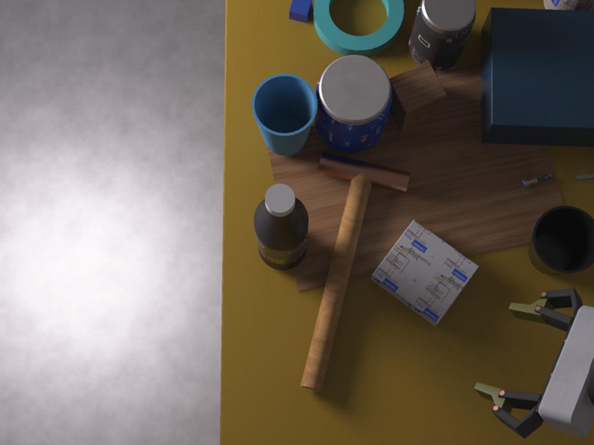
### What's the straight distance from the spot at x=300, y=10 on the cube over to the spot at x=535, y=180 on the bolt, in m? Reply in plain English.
Around 0.362 m.

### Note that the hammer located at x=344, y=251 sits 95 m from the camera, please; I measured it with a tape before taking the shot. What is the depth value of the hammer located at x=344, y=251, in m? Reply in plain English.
About 1.232 m, going by the photo. Is 95 m a typo?

